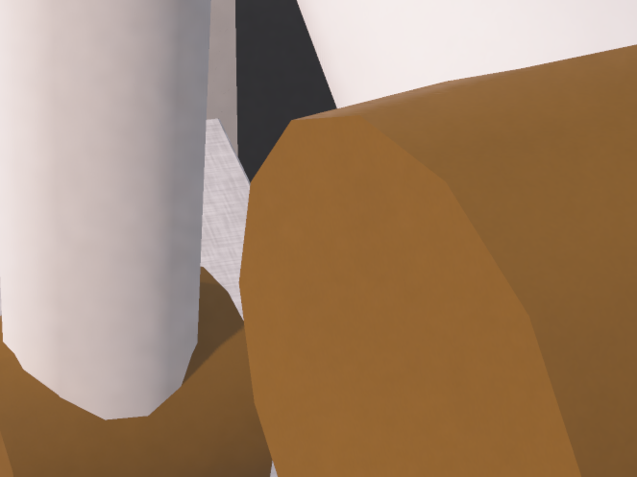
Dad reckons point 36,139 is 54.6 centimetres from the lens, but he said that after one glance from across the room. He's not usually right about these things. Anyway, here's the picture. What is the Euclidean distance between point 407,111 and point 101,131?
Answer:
~37.4 centimetres
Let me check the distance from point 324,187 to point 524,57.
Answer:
~3.7 centimetres
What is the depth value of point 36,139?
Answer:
~63.7 centimetres
